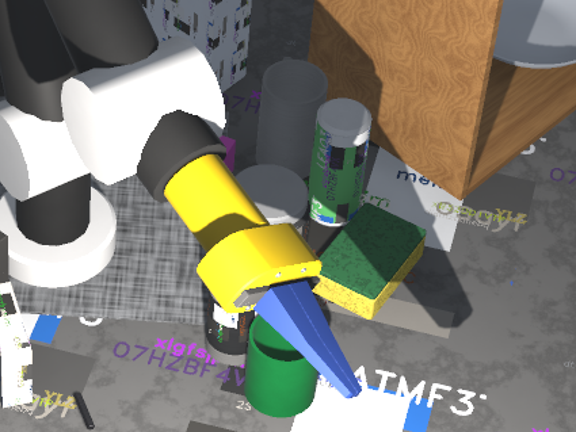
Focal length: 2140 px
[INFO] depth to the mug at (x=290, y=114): 2.1 m.
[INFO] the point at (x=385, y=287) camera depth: 2.04 m.
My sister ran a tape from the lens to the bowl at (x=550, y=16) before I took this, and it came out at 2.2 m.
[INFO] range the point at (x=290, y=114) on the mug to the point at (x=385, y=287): 0.19 m.
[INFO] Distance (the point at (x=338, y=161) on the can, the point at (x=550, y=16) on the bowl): 0.39 m.
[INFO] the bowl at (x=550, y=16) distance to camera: 2.2 m.
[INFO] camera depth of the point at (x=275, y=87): 2.01 m.
